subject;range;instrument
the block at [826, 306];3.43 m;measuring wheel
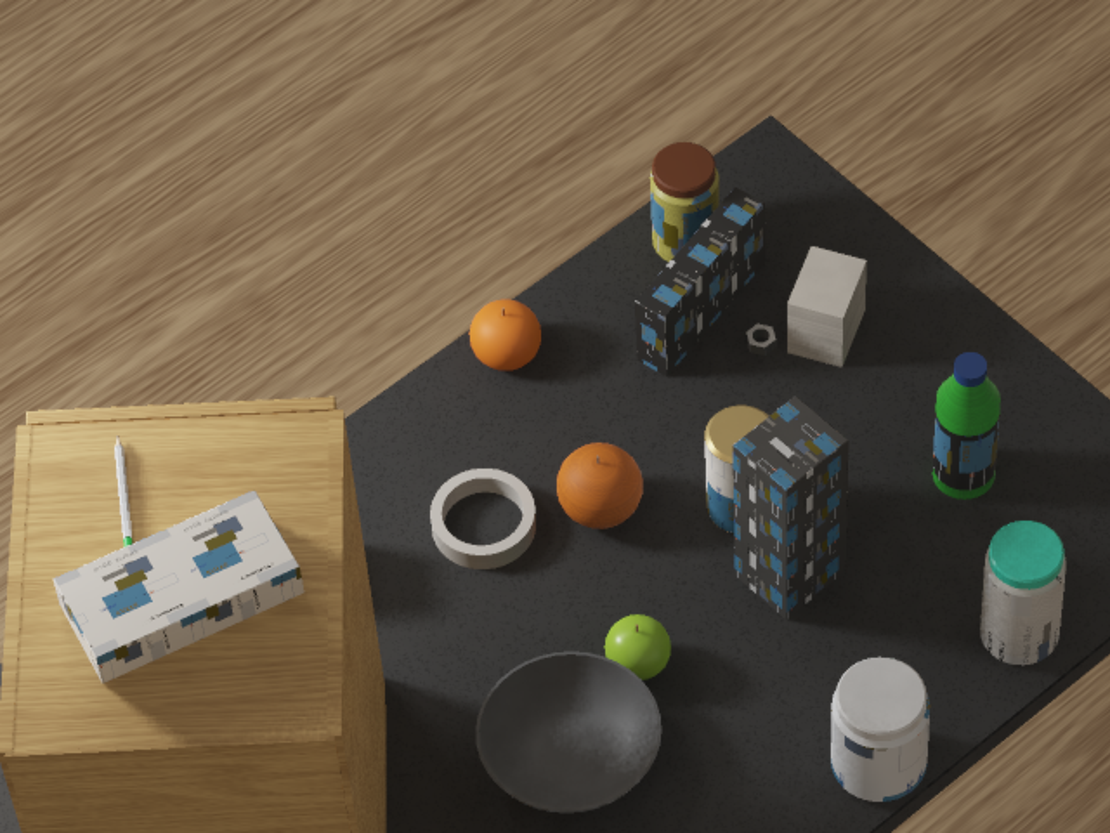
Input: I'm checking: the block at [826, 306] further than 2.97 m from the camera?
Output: Yep.
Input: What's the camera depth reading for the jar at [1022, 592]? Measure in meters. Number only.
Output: 3.22
